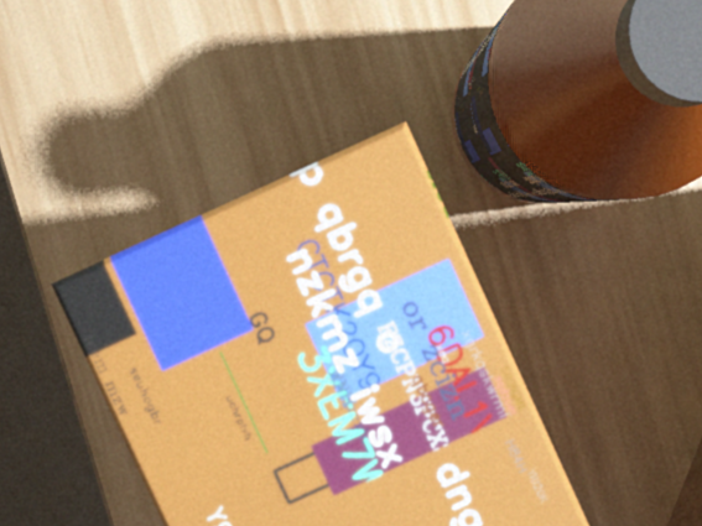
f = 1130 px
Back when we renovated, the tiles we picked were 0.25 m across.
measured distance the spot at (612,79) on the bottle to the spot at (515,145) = 0.051 m
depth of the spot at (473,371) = 0.154 m
